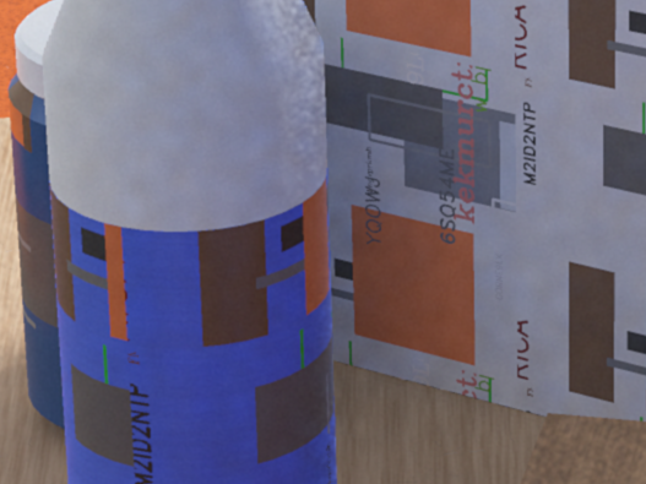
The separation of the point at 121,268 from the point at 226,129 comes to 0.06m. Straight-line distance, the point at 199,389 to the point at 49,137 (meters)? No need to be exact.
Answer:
0.09m.
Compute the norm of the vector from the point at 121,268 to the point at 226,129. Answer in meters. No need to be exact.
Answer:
0.06m.
